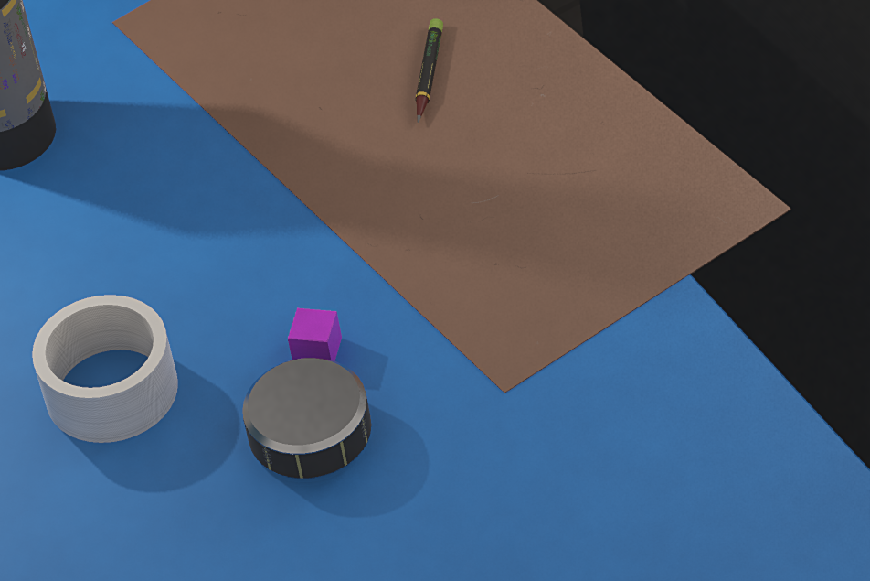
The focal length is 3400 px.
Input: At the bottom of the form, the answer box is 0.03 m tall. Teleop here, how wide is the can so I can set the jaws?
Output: 0.08 m
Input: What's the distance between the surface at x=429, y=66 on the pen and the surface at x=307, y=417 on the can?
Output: 0.36 m
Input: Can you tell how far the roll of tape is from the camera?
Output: 2.39 m
